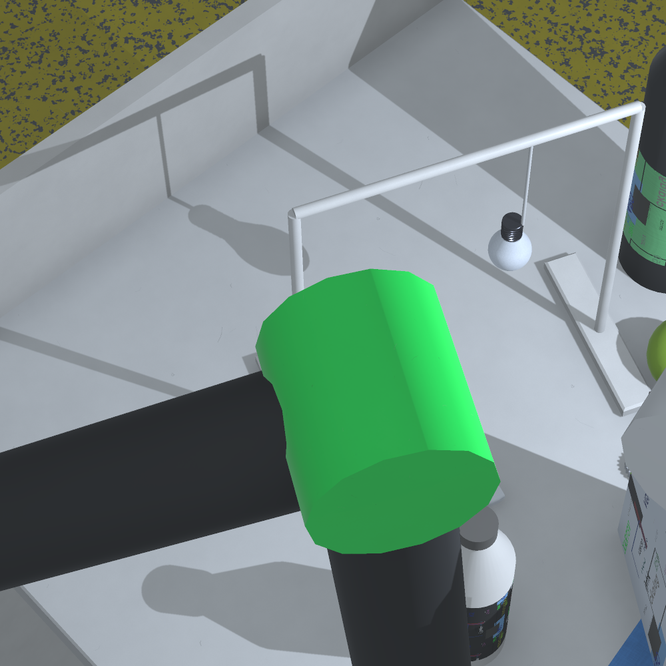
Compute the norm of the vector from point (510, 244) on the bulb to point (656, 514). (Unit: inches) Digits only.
9.2
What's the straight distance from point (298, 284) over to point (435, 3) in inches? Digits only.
21
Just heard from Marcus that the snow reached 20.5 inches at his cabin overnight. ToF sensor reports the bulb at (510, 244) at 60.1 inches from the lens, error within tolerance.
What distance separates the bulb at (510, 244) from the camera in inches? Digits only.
60.1
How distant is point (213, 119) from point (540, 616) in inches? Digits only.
20.6
